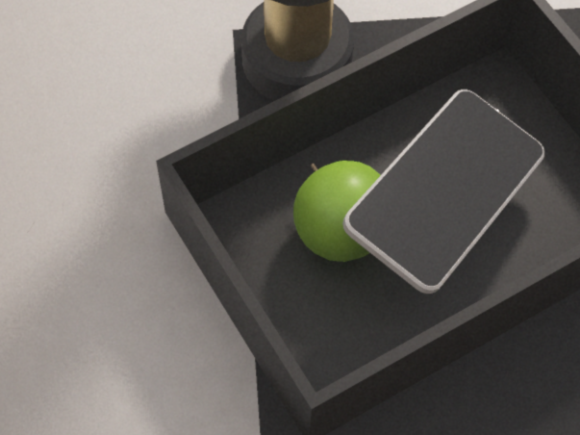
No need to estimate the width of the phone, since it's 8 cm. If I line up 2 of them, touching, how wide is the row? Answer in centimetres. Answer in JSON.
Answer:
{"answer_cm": 16}
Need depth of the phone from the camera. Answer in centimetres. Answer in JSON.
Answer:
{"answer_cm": 84.7}
